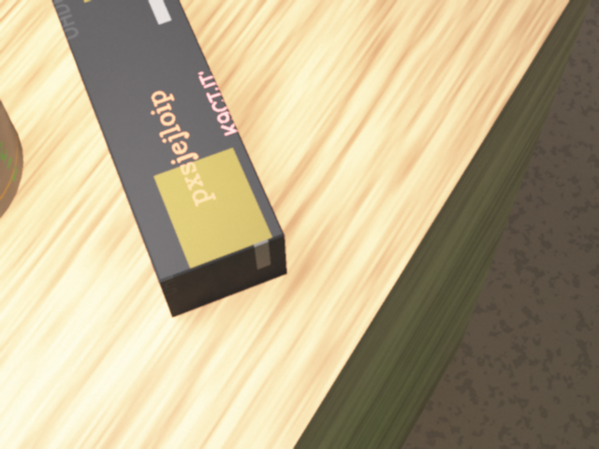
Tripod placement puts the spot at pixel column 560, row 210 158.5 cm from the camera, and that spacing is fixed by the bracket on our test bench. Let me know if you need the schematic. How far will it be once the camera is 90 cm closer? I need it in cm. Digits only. 68.5
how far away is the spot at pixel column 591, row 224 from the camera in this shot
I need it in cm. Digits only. 157.4
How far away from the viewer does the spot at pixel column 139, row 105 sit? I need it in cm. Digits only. 57
